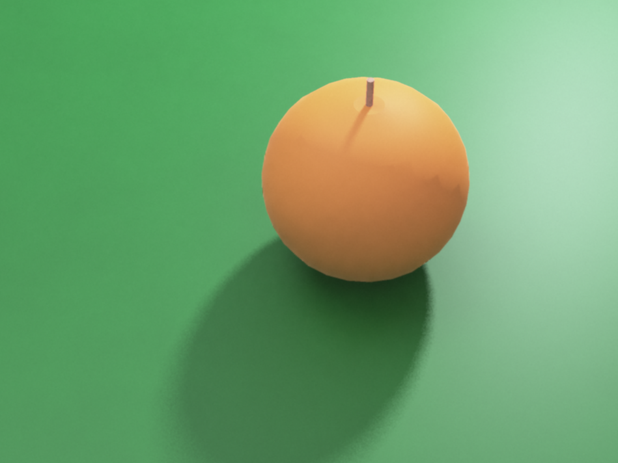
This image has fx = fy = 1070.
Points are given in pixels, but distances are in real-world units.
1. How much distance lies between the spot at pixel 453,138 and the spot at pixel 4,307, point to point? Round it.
approx. 0.17m
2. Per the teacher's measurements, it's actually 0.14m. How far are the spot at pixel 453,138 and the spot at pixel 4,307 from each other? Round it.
0.14m
